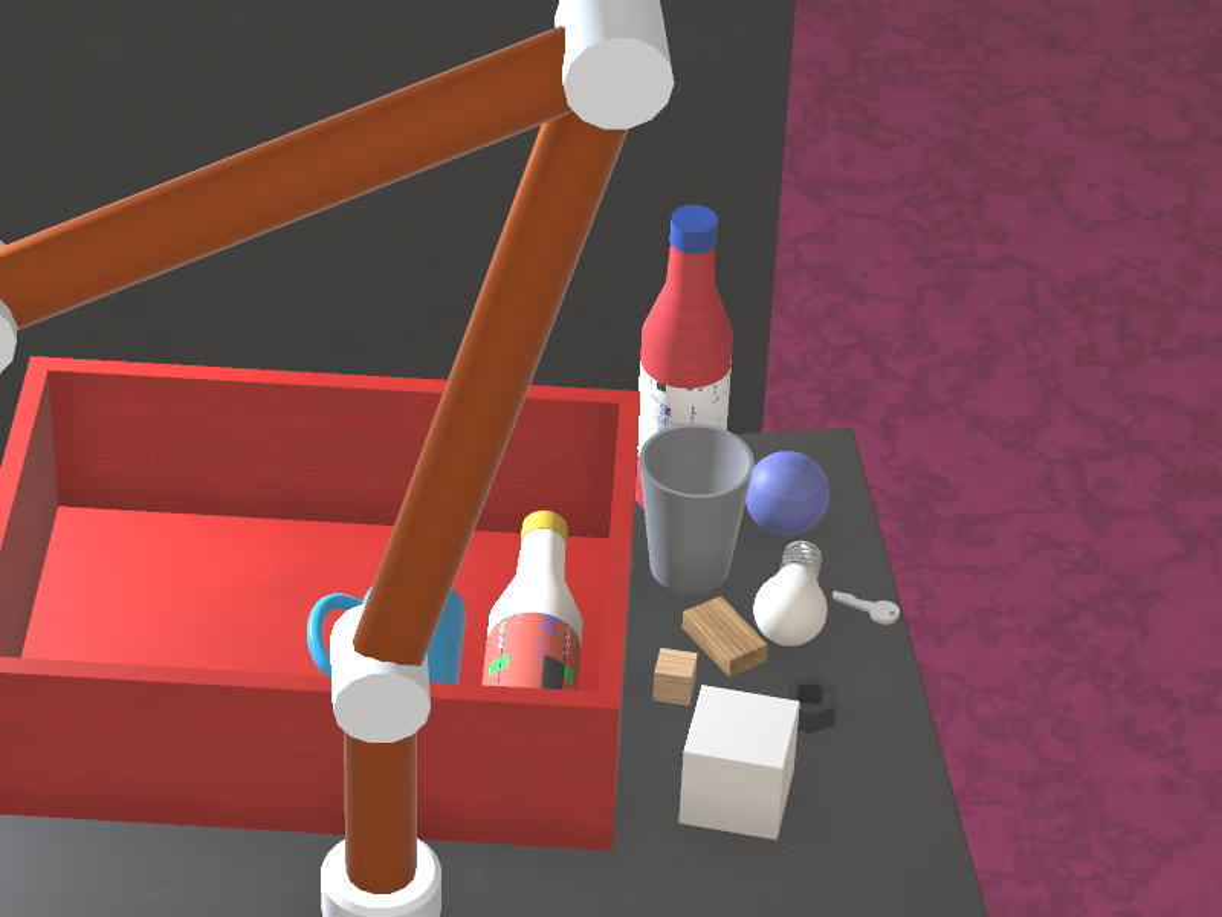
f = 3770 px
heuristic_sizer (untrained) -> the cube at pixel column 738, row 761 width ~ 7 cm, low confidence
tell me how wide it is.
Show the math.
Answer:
Distance from the camera ≈ 229.5 cm
Edges: (683, 752), (793, 771)
Span in the image = √((793 - 683)² + (771 - 752)²) = 112 px
True span = distance from the camera · span in the image / focal length = 229.5 · 112 / 3770 = 6.8 cm
